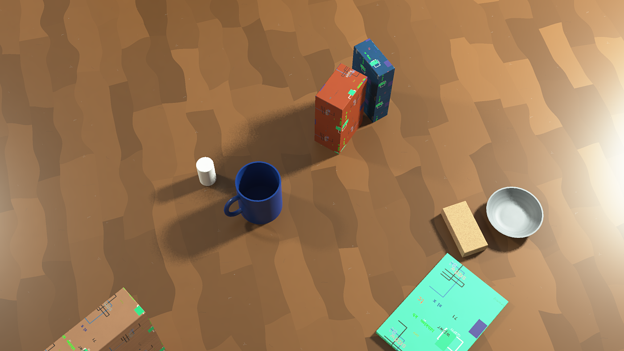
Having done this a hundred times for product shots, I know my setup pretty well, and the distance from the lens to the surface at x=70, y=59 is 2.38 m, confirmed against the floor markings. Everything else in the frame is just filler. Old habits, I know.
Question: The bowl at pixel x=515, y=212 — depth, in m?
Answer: 2.14

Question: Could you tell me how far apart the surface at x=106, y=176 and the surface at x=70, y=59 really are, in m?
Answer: 0.43

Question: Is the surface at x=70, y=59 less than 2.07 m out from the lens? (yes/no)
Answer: no

